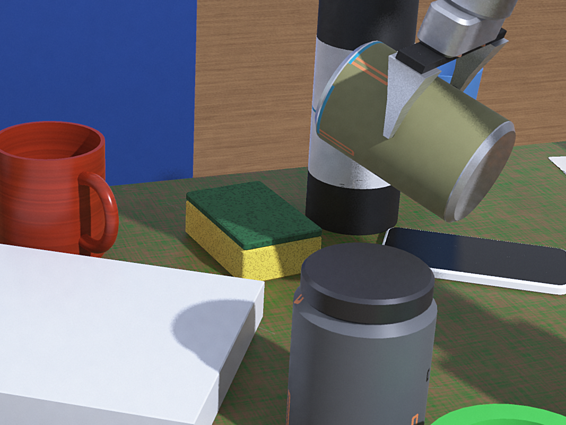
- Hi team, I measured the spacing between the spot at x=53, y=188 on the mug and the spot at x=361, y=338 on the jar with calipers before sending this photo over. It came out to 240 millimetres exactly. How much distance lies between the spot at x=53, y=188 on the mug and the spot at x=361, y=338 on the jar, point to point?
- 240 millimetres
